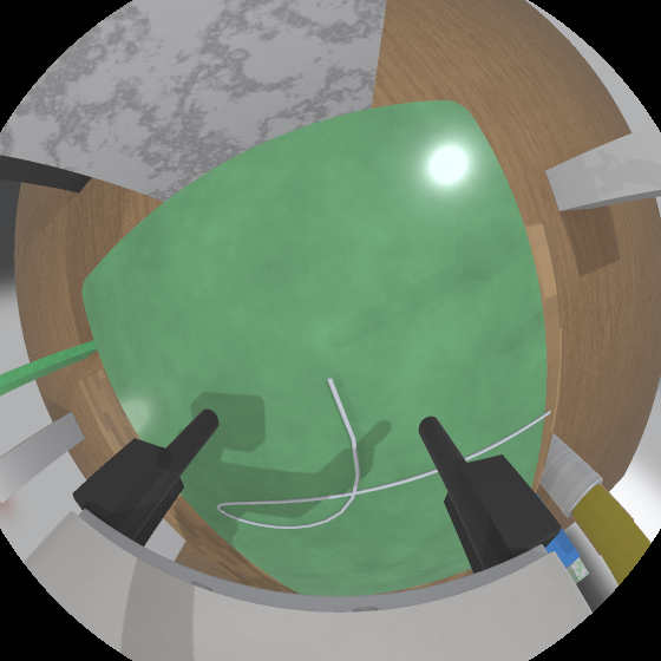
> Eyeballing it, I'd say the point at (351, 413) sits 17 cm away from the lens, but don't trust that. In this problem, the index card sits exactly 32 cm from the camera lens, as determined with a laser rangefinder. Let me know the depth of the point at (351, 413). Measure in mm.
152 millimetres
